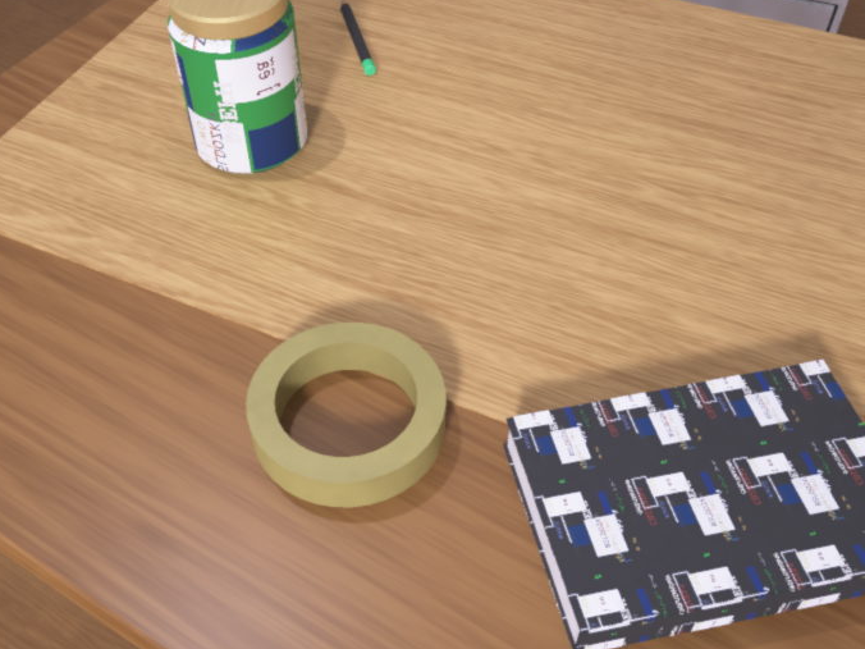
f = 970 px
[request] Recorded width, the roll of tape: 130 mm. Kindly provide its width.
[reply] 130 mm
